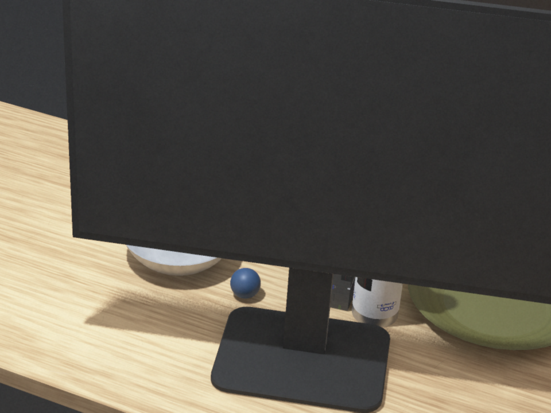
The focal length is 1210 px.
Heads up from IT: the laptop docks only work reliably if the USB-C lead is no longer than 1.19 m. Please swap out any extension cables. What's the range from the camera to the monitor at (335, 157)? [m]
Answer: 1.41 m
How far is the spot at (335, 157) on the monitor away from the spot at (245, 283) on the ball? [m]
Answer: 0.32 m
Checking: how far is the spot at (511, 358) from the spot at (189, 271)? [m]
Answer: 0.45 m
